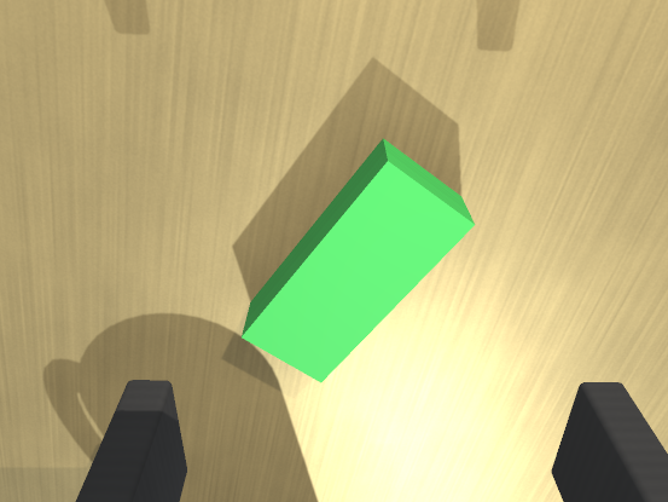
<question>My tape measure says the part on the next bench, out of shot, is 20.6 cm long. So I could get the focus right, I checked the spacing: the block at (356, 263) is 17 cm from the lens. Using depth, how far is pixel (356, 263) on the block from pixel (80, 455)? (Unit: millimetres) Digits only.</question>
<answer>168</answer>
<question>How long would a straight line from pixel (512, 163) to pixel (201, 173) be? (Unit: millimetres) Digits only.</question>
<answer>102</answer>
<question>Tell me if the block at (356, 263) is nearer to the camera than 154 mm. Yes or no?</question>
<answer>No</answer>
